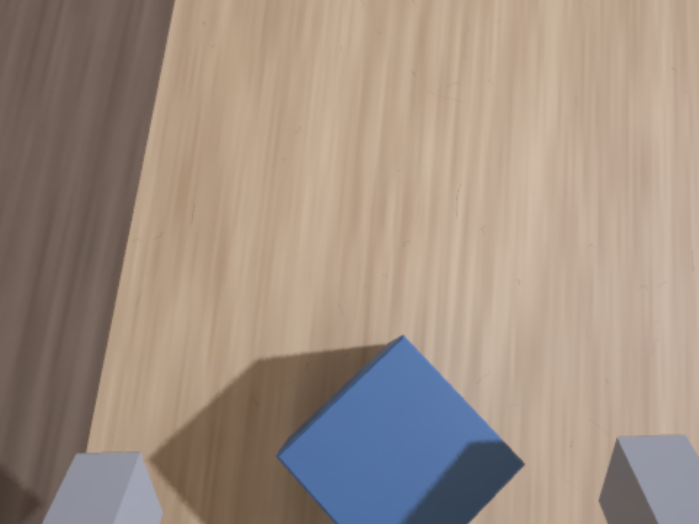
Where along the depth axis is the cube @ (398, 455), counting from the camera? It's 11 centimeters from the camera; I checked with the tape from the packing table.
11 centimeters
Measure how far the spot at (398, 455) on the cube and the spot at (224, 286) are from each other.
6.4 centimeters
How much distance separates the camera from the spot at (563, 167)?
15.8 centimeters
